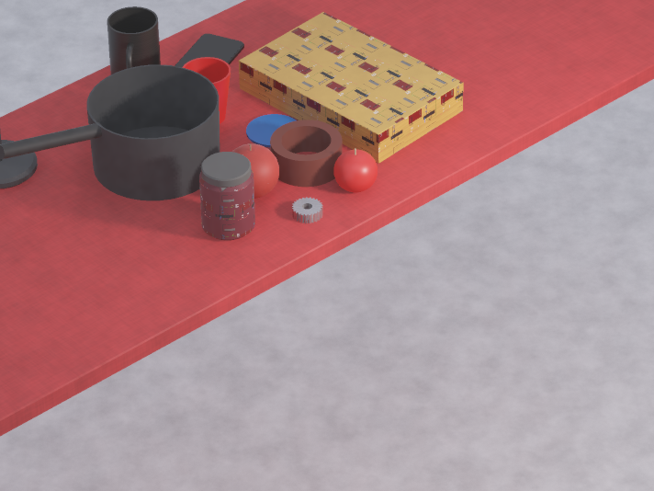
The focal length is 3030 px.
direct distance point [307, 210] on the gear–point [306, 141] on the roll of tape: 0.17m
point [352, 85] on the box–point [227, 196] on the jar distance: 0.38m
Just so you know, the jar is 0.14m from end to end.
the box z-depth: 5.12m
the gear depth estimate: 4.9m
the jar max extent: 0.14m
